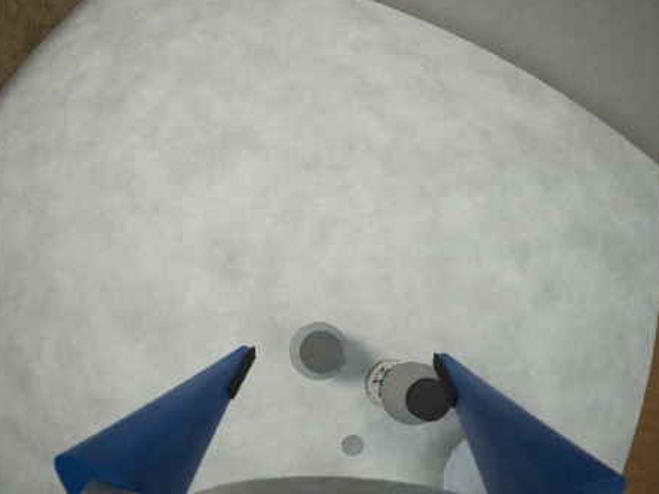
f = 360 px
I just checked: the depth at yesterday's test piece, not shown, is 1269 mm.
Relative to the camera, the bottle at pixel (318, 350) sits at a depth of 239 mm.
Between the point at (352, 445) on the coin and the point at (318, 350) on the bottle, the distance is 142 mm.
